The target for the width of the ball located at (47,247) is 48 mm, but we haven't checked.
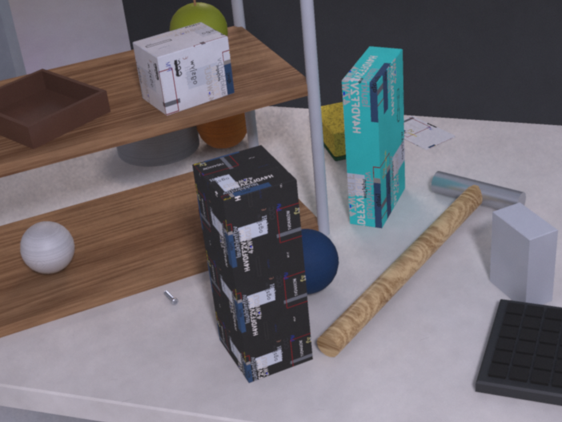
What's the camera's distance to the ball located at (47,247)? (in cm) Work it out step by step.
True span ≈ 5.6 cm
Edges: (20, 247), (74, 247)
Apparent span = 74 - 20 = 54 px
Focal length ≈ 990 px
Depth = focal length * true span / apparent span = 990 * 5.6 / 54 = 102.7 cm
